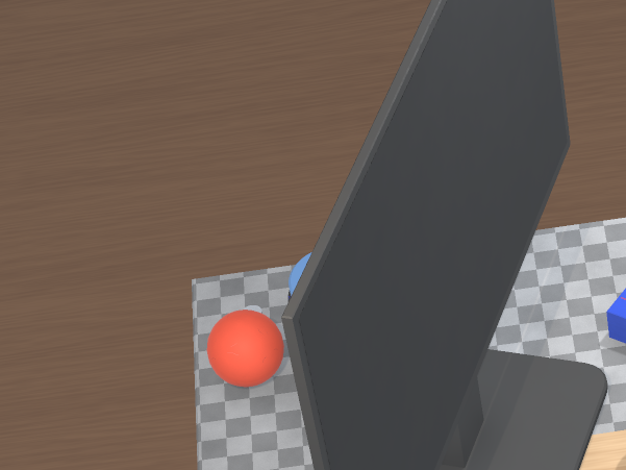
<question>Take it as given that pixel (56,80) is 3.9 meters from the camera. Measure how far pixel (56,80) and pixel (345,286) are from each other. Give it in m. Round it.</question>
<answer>1.9 meters</answer>
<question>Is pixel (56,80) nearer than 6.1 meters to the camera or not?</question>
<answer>yep</answer>
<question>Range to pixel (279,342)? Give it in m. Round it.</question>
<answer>2.5 meters</answer>
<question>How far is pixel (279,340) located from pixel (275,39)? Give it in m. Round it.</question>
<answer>1.4 meters</answer>
